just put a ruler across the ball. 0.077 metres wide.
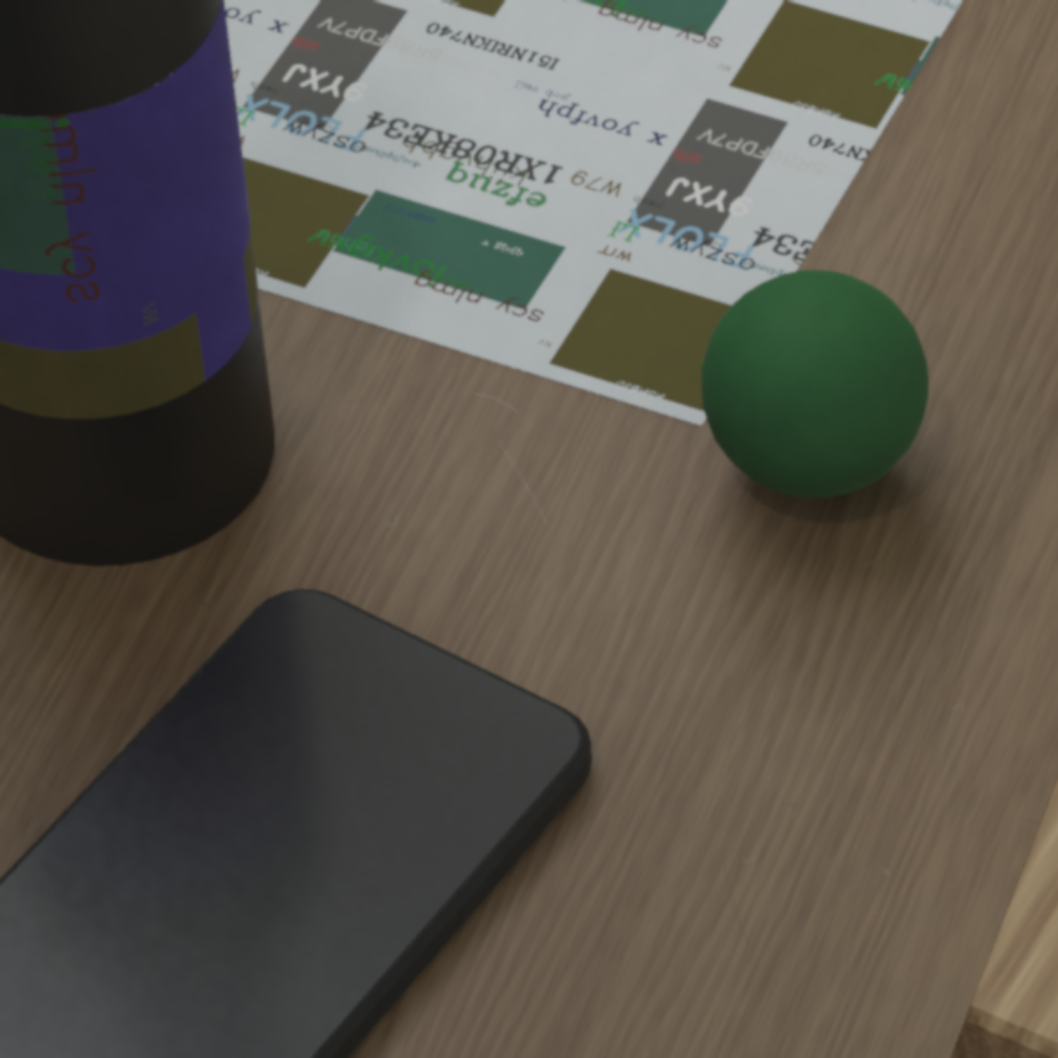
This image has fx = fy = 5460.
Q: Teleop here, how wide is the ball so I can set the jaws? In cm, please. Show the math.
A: Real size = 7.7 cm (as stated)
No estimate is needed, so the answer is 7.7 cm.
